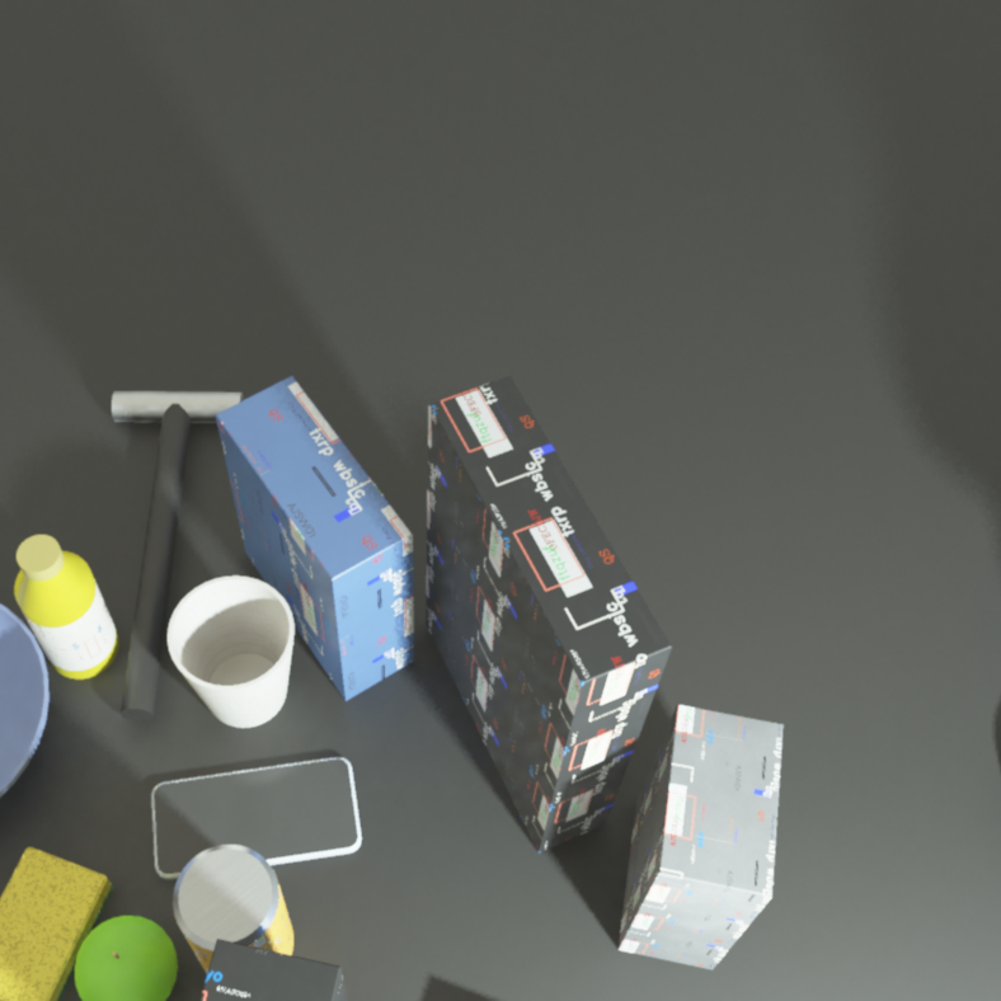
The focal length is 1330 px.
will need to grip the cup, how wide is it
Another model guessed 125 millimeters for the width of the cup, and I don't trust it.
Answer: 95 millimeters
